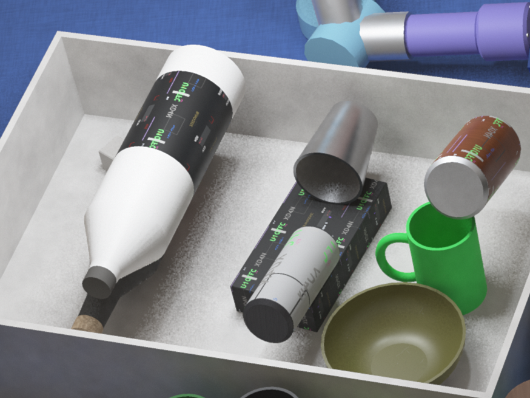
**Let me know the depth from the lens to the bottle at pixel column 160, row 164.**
3.13m.

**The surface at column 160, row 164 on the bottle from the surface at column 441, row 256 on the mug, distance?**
0.3m.

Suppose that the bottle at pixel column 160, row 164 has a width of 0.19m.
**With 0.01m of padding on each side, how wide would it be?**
0.21m.

